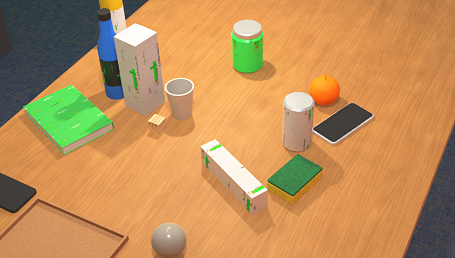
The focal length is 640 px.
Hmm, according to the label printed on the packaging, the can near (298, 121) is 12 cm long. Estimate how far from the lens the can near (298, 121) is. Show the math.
Actual size = 12.0 cm (as stated)
Edges: (296, 151), (299, 92)
Size in the image = √((299 − 296)² + (151 − 92)²) = 59 px
Depth = focal length × actual size / size in the image = 640 × 12.0 / 59 = 130.2 cm
